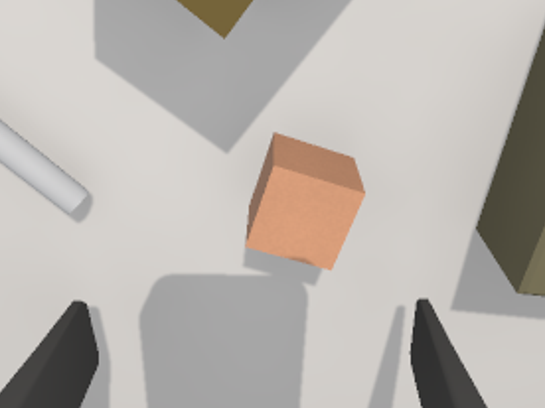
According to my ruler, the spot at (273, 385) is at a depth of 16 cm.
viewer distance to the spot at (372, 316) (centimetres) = 15
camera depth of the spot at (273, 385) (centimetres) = 16
